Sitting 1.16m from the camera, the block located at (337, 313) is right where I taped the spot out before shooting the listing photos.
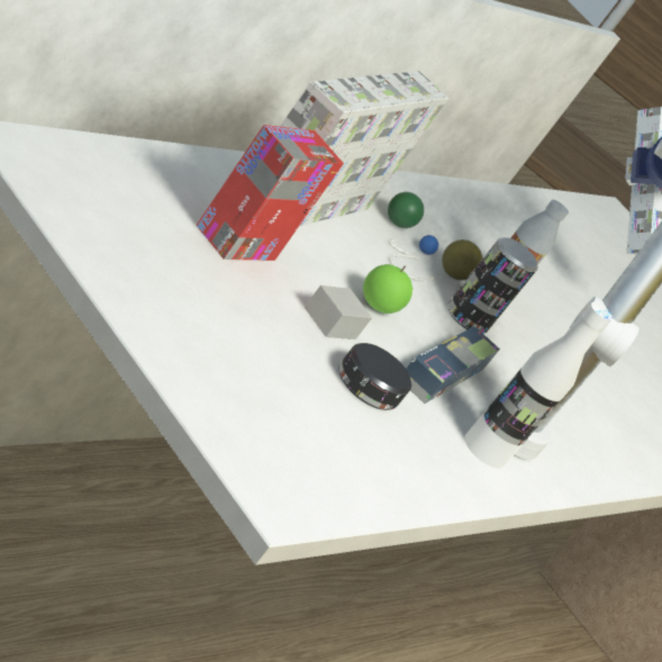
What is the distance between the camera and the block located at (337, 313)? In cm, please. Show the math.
Distance from the camera ≈ 116.0 cm, as given
Answer: 116.0 cm
